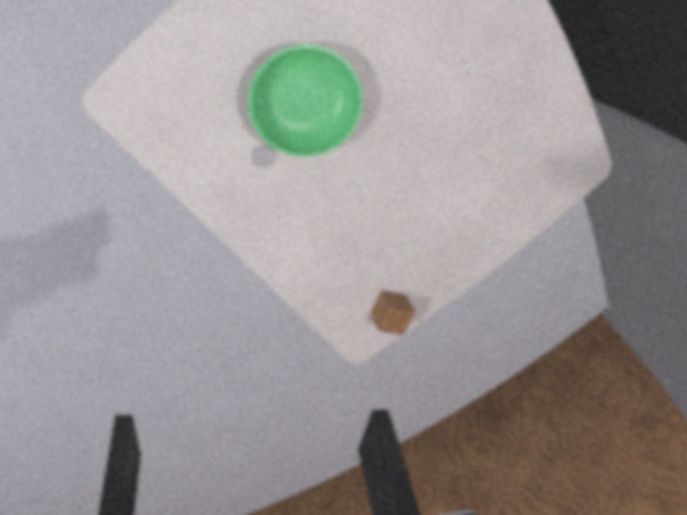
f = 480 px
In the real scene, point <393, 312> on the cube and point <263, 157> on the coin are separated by 0.18 m, point to point.
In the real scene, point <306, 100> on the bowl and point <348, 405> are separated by 0.35 m, point to point.
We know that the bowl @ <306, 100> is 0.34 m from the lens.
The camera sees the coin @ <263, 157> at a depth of 0.36 m.
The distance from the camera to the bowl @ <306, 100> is 0.34 m.
